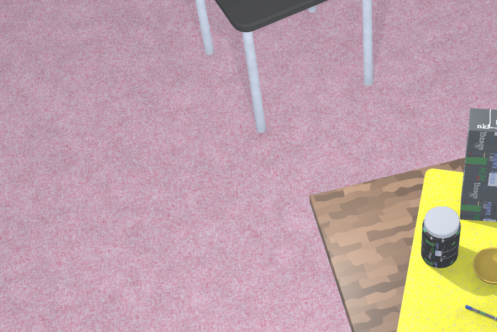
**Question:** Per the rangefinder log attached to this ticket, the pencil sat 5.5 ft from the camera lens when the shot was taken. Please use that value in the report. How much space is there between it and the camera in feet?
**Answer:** 5.5 ft

